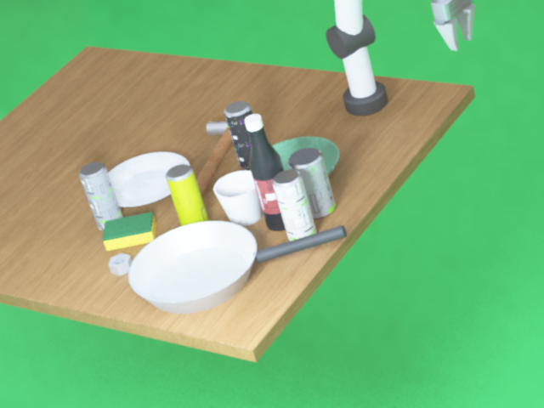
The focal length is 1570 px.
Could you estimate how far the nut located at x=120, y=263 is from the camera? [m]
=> 2.92 m.
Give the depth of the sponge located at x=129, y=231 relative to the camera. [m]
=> 2.99 m.
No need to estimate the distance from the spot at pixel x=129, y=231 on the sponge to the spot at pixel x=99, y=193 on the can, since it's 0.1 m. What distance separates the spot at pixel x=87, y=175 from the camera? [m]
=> 3.13 m.
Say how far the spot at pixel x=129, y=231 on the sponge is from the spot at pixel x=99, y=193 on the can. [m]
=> 0.1 m.
